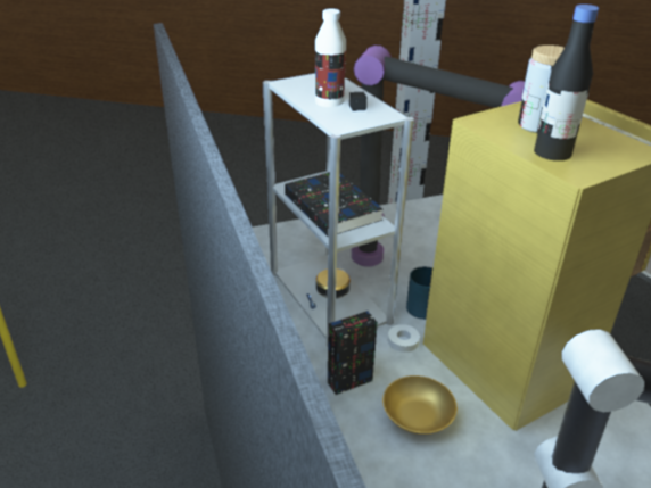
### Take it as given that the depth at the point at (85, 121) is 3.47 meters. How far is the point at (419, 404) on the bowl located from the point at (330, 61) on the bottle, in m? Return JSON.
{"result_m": 0.58}

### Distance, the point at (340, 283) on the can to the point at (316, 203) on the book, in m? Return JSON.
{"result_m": 0.21}

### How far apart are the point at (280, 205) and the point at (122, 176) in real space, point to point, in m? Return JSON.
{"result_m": 0.79}

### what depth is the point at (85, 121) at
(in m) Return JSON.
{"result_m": 3.47}

